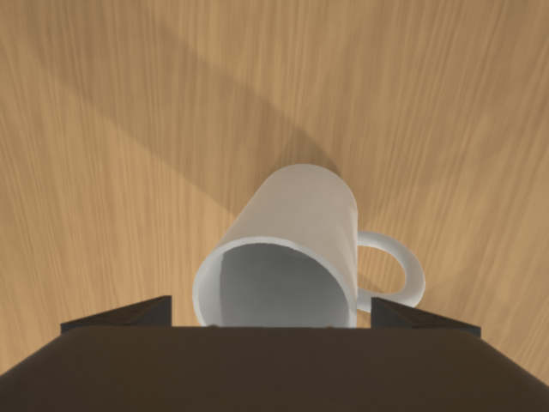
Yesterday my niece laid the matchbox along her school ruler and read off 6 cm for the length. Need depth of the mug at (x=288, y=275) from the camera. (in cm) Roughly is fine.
26

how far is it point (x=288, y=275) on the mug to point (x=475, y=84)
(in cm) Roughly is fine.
17

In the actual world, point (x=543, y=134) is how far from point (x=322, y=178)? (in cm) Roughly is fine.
13

